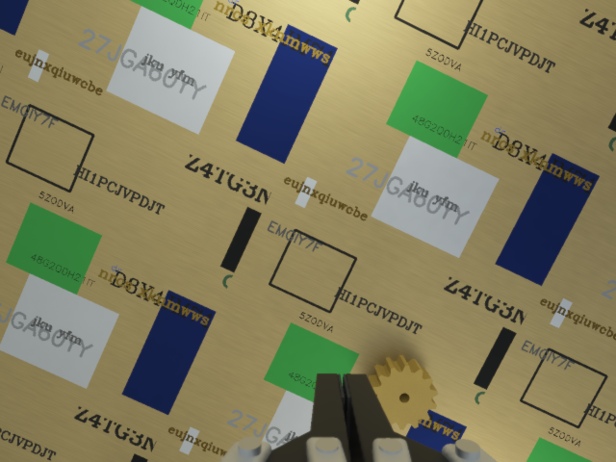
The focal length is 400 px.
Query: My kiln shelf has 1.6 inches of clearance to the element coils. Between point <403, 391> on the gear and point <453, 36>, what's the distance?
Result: I'd say 9.2 inches.
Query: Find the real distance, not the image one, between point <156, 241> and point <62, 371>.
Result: The distance is about 4.5 inches.
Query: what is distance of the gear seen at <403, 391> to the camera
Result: Roughly 10.4 inches.
